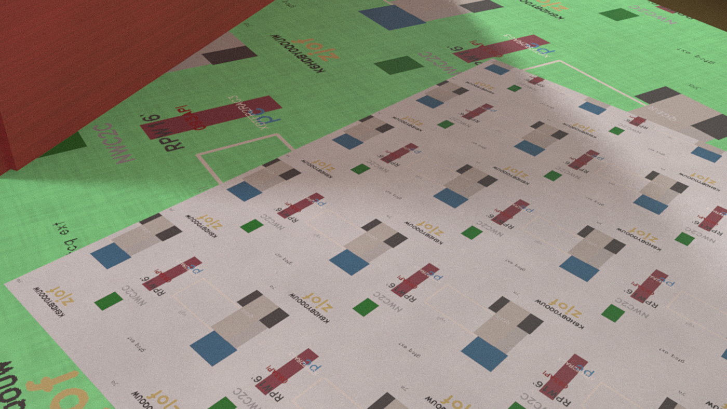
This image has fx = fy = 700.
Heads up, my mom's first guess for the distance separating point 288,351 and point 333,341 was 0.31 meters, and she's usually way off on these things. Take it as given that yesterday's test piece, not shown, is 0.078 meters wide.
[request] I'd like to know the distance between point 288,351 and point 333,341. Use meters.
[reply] About 0.015 meters.
